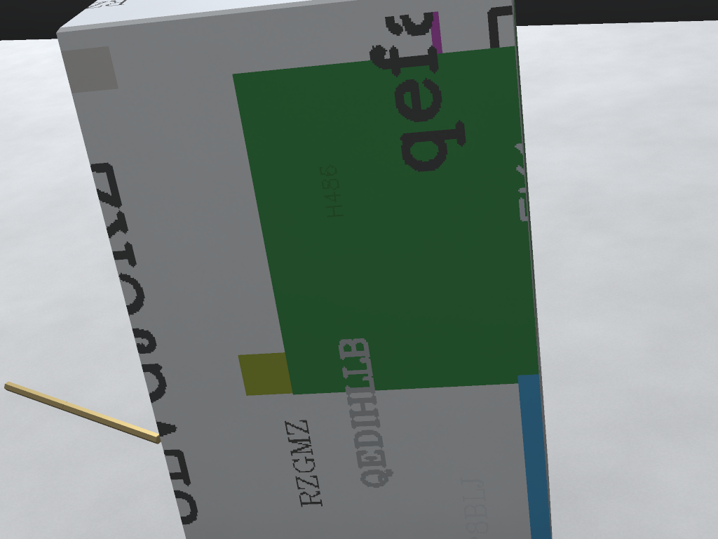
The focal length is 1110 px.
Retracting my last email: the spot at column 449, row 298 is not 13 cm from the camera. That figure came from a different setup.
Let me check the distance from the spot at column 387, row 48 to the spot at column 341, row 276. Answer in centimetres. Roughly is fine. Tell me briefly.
I'd say 5 cm.
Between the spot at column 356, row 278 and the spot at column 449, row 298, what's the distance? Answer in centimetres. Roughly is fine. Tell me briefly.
Roughly 2 cm.
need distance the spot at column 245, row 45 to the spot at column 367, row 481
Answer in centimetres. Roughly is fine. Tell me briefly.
Around 11 cm, point to point.
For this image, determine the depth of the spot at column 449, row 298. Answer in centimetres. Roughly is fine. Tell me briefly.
Maybe 25 cm.
